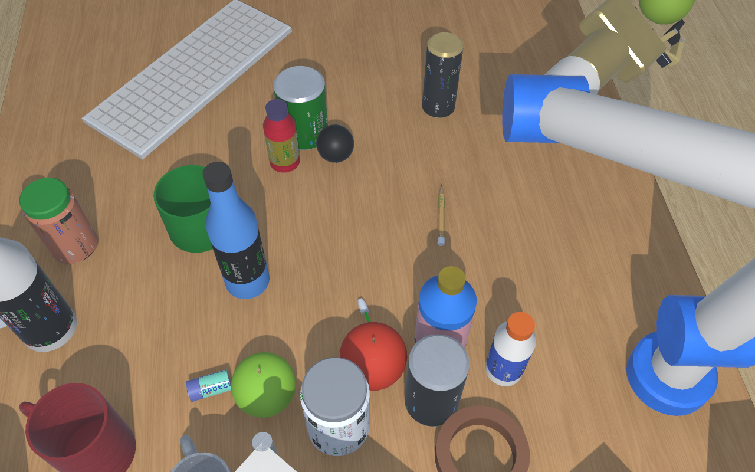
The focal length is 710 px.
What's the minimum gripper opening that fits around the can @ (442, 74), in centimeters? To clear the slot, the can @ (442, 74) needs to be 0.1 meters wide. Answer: 5.1
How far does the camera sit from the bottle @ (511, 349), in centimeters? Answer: 80.1
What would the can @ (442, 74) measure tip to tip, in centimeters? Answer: 13.5
